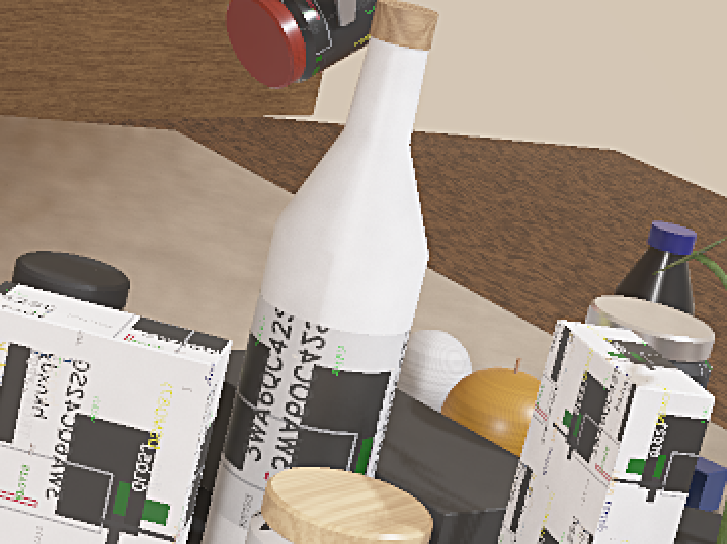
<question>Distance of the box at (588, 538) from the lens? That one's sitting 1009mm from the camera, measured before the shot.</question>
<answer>That's 1009mm.</answer>
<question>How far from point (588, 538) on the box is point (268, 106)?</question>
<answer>6143mm</answer>
